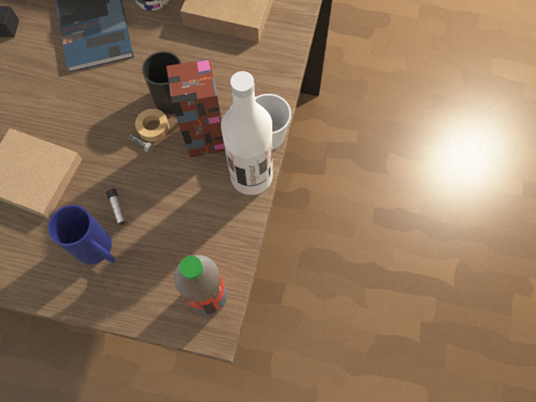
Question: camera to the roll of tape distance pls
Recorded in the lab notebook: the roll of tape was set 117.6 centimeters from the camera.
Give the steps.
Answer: Depth ≈ 117.6 cm (from the question)
So the depth is 117.6 cm.
